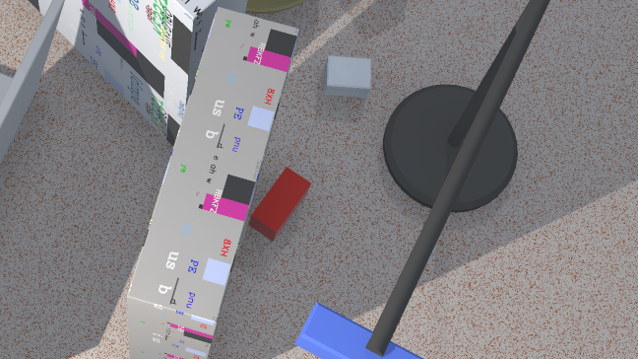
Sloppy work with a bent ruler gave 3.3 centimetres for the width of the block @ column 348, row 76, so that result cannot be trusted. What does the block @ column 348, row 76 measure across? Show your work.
Depth ≈ 111.2 cm
Edges: (324, 75), (370, 78)
Size in the image = √((370 − 324)² + (78 − 75)²) = 46 px
Focal length ≈ 1270 px
True size = depth × size in the image ÷ focal length = 111.2 × 46 ÷ 1270 = 4.0 cm
